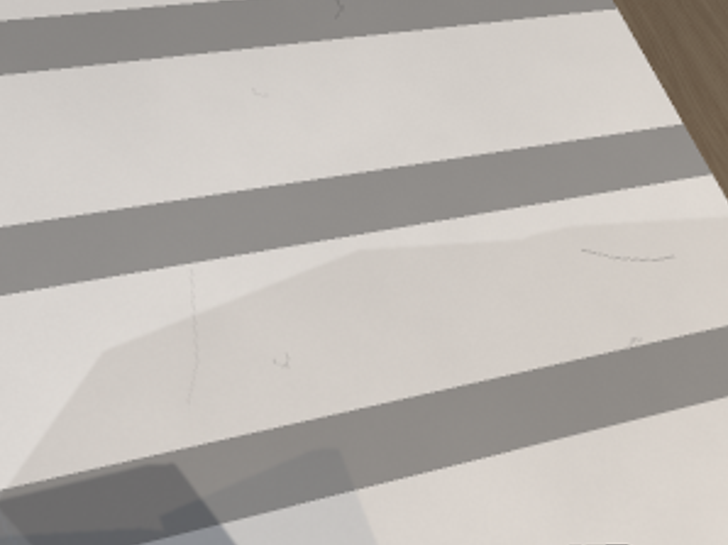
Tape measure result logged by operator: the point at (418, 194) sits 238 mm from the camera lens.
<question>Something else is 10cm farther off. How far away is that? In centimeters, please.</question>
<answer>33.8cm</answer>
